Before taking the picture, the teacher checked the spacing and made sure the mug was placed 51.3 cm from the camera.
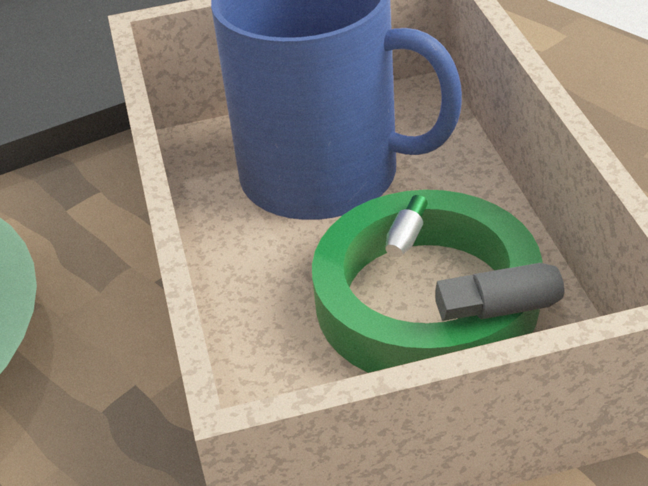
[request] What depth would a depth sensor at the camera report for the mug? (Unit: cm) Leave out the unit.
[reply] 51.3
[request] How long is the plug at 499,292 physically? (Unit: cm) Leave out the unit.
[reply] 5.5
